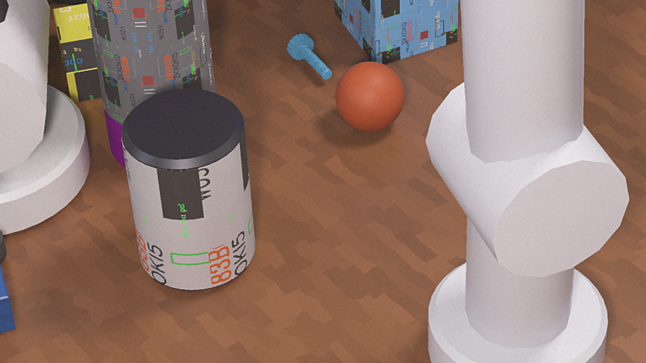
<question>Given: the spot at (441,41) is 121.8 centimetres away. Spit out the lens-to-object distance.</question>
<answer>121.8 centimetres</answer>
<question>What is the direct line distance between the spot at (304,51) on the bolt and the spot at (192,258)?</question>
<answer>approx. 23 centimetres</answer>
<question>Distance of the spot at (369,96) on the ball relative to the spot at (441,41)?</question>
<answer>approx. 11.4 centimetres</answer>
